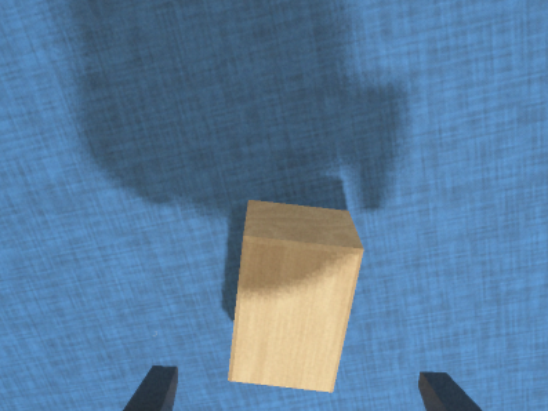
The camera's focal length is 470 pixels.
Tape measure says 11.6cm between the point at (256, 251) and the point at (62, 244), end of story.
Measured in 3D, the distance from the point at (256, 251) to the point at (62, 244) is 11.6cm.
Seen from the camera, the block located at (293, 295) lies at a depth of 20.2cm.
